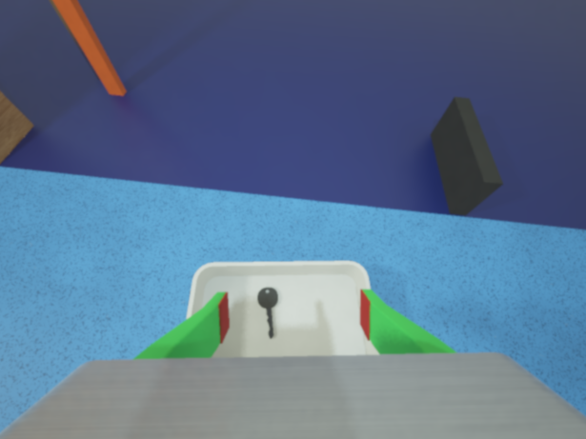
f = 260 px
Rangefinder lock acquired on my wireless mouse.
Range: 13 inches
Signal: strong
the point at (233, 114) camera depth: 69 inches.
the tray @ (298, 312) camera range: 11 inches.
